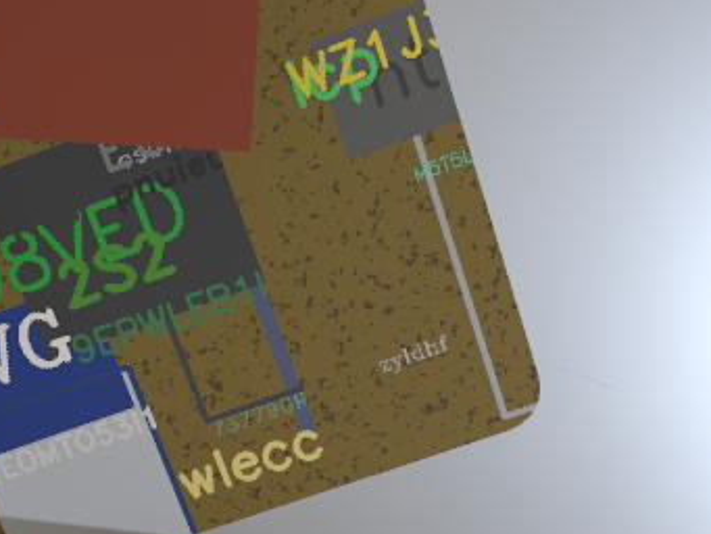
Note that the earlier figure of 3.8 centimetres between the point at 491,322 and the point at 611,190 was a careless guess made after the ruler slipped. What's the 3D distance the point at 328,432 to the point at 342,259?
4.6 centimetres

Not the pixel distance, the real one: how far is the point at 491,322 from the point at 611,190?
4.3 centimetres

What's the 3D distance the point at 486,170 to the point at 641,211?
3.9 centimetres

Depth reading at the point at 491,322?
27.8 centimetres

